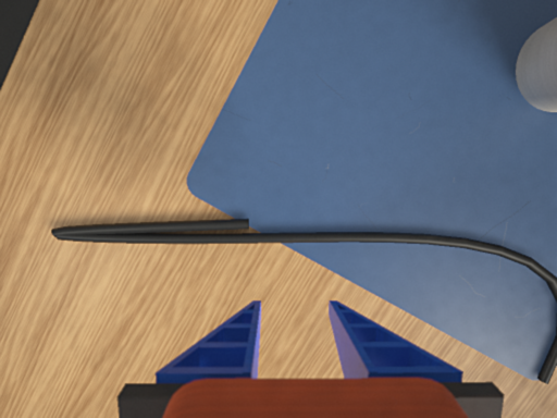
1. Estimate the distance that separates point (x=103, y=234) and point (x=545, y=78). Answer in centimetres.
27.3 centimetres
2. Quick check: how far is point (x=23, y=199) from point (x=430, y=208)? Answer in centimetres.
26.3 centimetres
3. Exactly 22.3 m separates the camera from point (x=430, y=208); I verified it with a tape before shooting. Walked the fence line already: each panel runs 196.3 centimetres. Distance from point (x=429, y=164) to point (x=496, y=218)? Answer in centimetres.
5.8 centimetres
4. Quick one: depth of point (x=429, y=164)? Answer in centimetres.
21.9 centimetres
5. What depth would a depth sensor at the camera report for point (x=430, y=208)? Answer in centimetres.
It looks closer to 22.3 centimetres, so I'd double-check that 22.3 m.
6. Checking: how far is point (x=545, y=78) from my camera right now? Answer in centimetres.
18.6 centimetres
